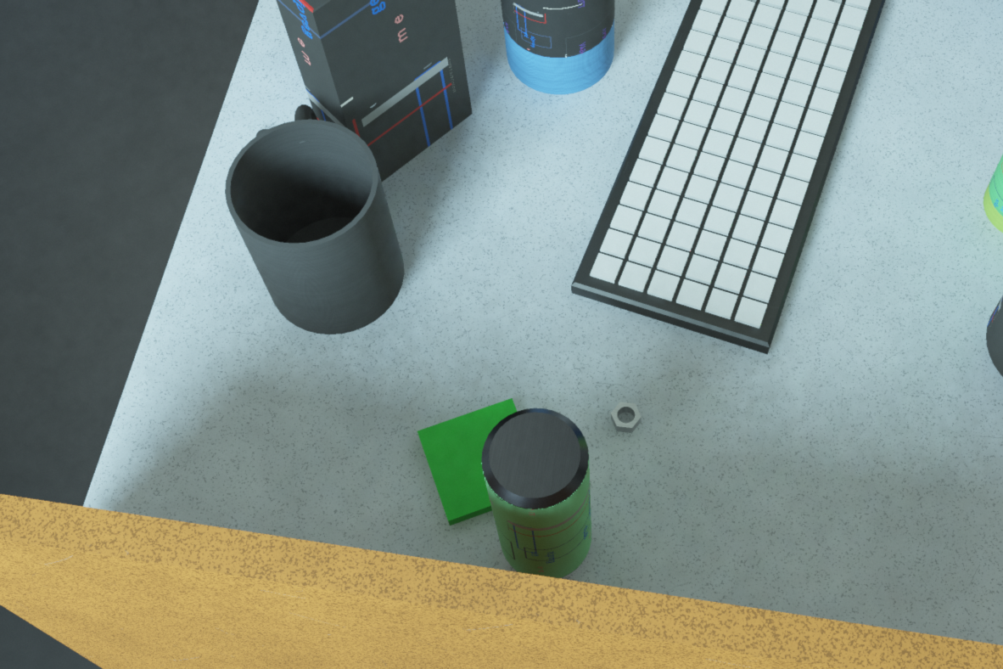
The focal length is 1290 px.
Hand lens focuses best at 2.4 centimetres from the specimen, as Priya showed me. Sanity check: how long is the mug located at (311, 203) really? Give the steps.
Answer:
Depth ≈ 78.4 cm
Edge pixels: (273, 127), (369, 323)
Apparent size = √((369 − 273)² + (323 − 127)²) = 218 px
Physical size = depth × apparent size / focal length = 78.4 × 218 / 1290 = 13.2 cm
